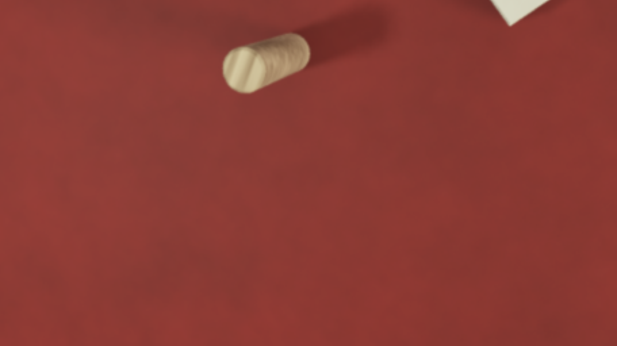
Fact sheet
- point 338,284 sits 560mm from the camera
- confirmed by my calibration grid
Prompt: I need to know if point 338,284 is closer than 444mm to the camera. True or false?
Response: False

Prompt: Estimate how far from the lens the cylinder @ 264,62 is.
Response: 428mm

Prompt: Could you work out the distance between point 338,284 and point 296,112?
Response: 141mm

